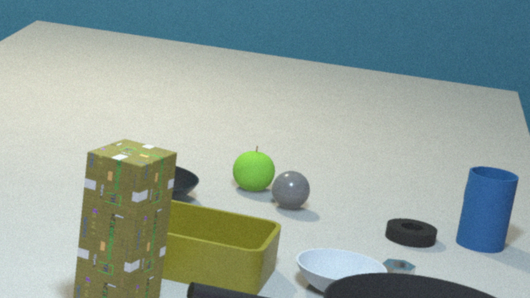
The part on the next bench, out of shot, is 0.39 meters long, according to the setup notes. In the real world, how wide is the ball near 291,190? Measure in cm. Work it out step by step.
Depth ≈ 196.4 cm
Edges: (272, 189), (309, 189)
Span in the image = 309 − 272 = 37 px
Focal length ≈ 1340 px
Actual span = depth × span in the image / focal length = 196.4 × 37 / 1340 = 5.4 cm
